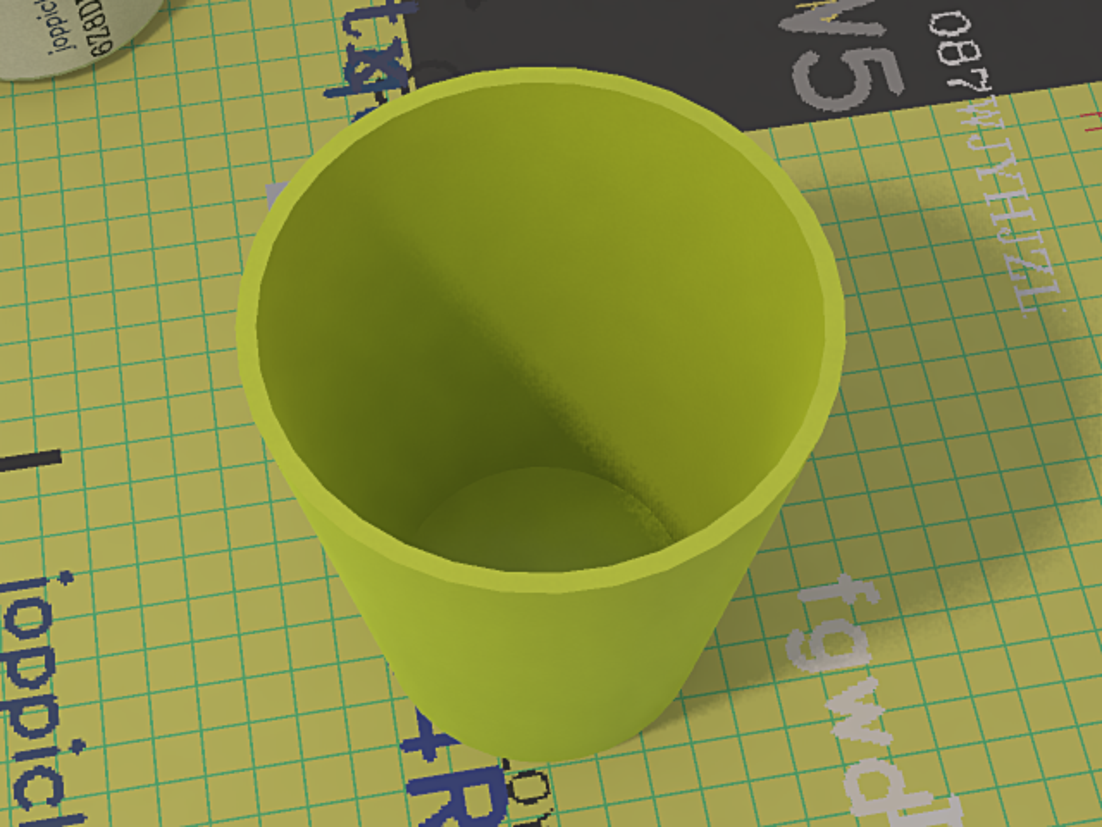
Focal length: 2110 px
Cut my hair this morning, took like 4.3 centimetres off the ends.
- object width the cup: 8.7 centimetres.
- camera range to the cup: 39.4 centimetres.
